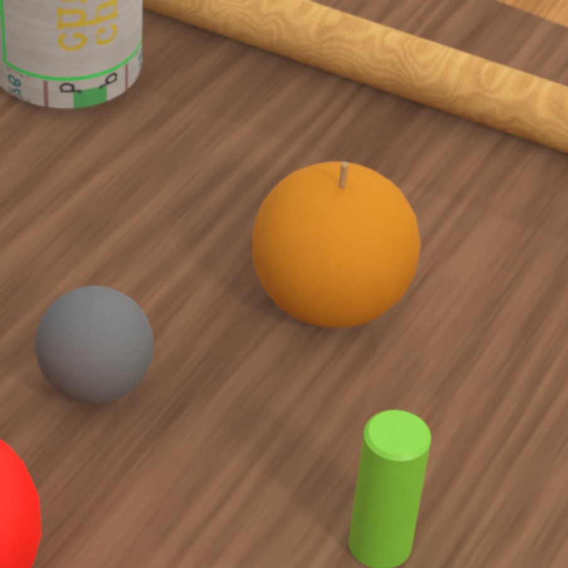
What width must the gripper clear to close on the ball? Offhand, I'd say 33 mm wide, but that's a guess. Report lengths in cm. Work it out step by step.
Distance ≈ 62.0 cm
Edges: (35, 345), (153, 345)
Size in the image = 153 - 35 = 118 px
Focal length ≈ 1860 px
Physical size = distance × size in the image / focal length = 62.0 × 118 / 1860 = 3.9 cm
